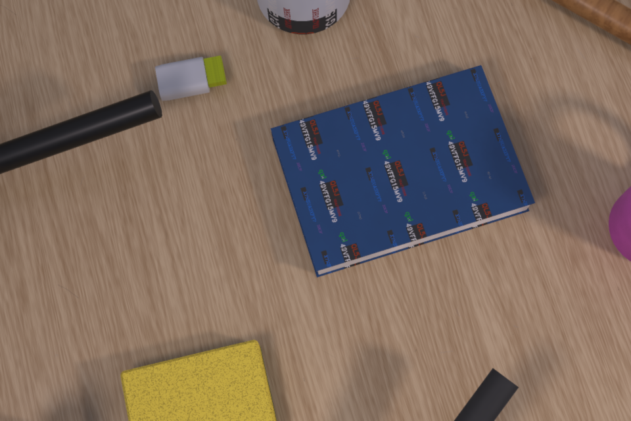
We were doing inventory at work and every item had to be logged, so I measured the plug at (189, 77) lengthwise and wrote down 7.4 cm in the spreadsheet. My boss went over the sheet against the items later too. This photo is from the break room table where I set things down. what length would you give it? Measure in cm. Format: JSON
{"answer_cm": 7.4}

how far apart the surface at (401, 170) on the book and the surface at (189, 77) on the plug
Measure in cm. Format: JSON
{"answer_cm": 26}

